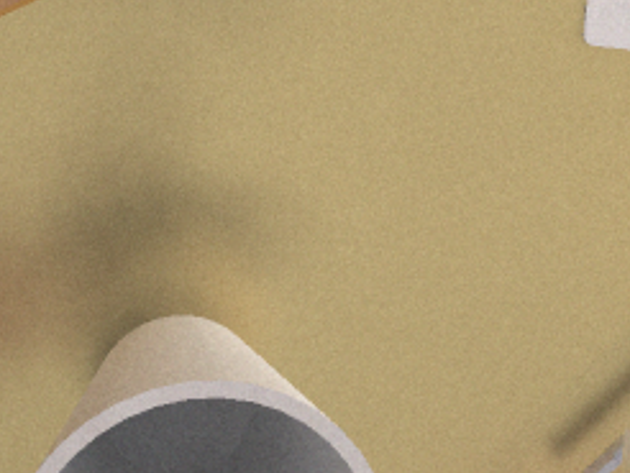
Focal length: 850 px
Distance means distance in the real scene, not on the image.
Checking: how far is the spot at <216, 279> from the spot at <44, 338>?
approx 4.9 centimeters

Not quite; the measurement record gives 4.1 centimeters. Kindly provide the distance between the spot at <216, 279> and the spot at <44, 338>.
I'll go with the given 4.1 centimeters.

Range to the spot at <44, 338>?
19.4 centimeters.

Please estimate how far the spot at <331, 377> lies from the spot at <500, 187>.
It comes to 6.3 centimeters.

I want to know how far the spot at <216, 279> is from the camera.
20 centimeters.

